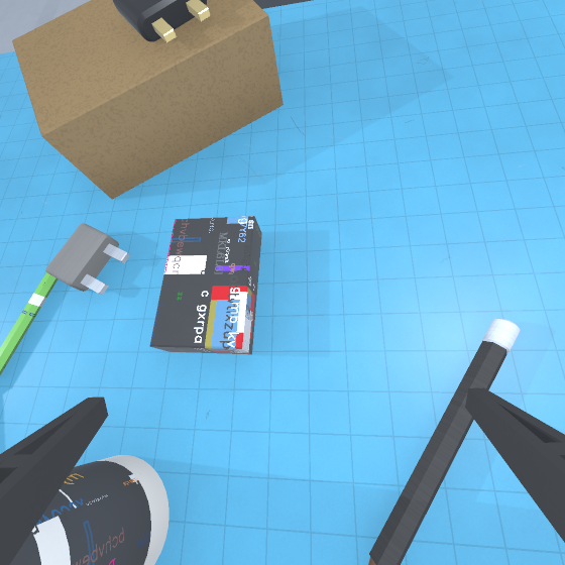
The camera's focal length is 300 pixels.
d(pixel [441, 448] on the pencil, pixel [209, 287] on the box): 4.9 inches.
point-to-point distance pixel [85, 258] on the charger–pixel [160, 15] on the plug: 5.5 inches.
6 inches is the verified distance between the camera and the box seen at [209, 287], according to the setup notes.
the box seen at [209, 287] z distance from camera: 6 inches.
